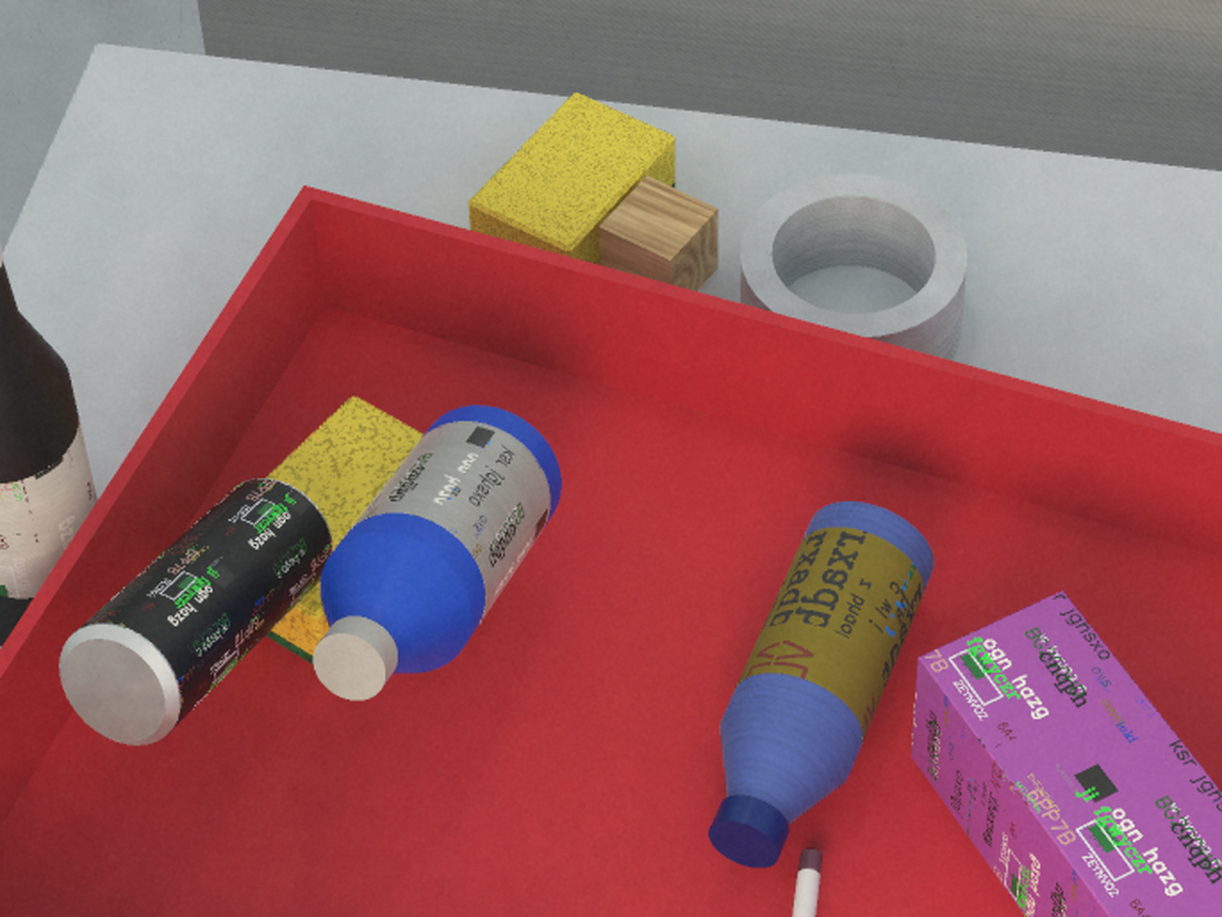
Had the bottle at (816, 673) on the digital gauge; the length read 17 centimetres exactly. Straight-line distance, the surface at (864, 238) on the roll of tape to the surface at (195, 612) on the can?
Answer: It comes to 42 centimetres.
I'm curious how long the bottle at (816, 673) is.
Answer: 17 centimetres end to end.
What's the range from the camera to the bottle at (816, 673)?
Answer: 133 centimetres.
